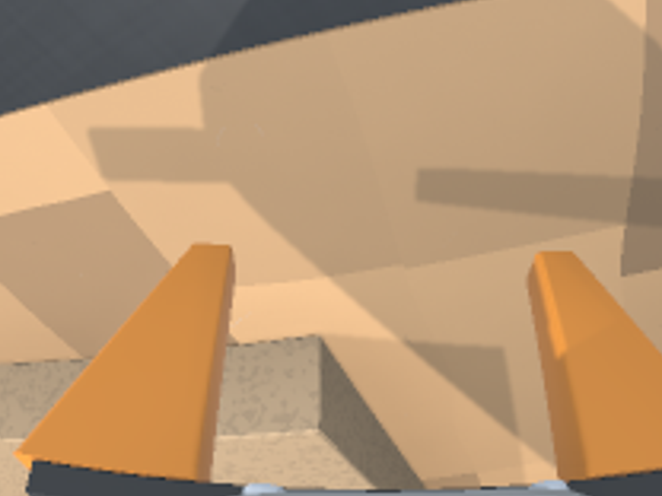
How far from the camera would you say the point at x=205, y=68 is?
Roughly 114 millimeters.

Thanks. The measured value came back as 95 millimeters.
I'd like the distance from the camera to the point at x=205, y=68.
95 millimeters.

